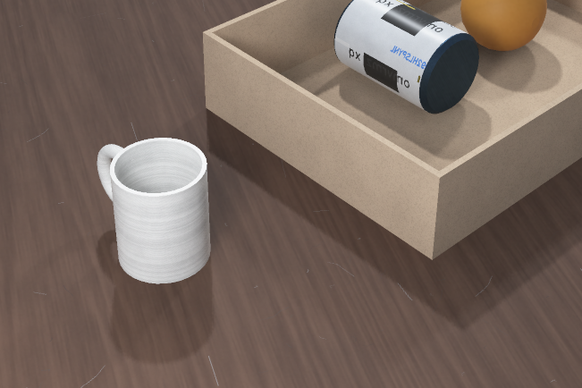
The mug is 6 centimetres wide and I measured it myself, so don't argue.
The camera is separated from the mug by 74 centimetres.
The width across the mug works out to 6 centimetres.
